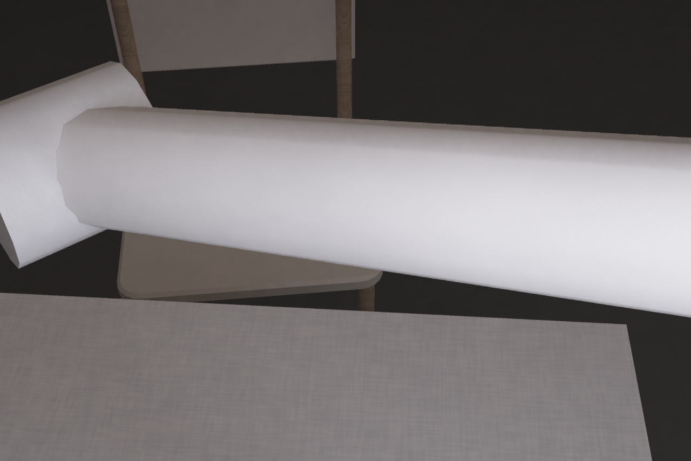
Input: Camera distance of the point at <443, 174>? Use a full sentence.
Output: Seen from the camera, the point at <443, 174> lies at a depth of 29.4 centimeters.
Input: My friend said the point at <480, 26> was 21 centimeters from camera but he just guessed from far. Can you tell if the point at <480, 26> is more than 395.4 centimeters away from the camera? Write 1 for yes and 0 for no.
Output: 0
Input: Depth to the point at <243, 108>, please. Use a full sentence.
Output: The point at <243, 108> sits 256.5 centimeters from the camera.
